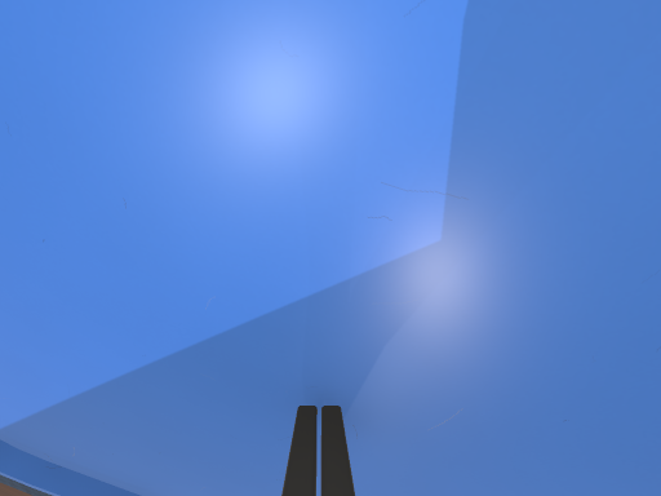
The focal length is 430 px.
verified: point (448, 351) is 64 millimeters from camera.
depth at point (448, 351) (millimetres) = 64
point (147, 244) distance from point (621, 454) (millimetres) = 82
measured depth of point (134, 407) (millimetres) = 105
